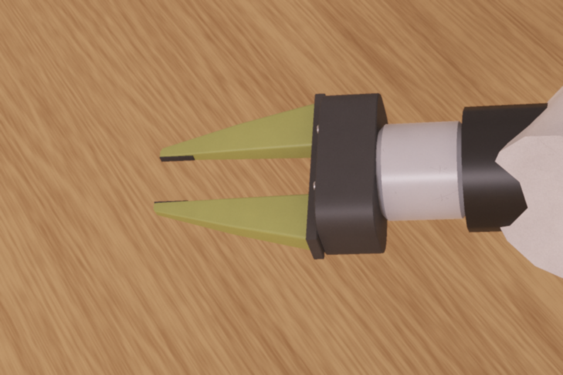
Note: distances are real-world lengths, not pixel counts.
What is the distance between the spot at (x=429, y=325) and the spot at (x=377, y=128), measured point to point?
0.213 metres
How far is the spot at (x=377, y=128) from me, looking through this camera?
0.762 metres
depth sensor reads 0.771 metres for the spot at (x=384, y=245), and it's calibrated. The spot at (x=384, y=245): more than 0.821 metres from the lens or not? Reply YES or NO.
NO
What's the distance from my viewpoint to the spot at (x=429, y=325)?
0.934 metres
